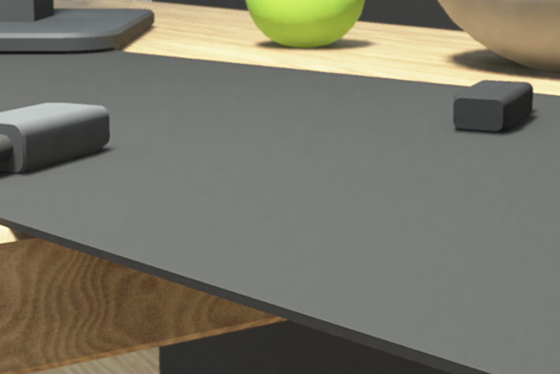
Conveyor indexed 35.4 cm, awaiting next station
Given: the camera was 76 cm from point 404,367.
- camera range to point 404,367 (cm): 76
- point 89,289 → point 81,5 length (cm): 59.3
